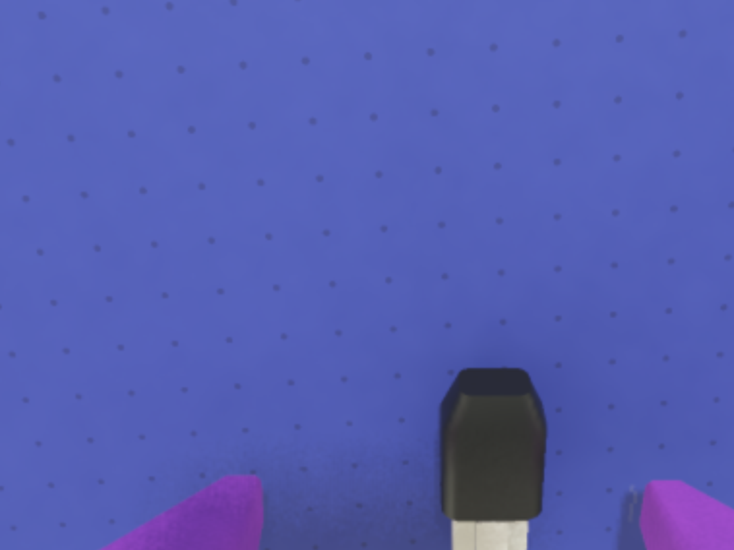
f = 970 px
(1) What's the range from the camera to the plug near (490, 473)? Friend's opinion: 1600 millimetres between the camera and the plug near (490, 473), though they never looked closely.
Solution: Roughly 146 millimetres
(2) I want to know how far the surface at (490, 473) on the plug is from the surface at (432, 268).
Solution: Roughly 32 millimetres
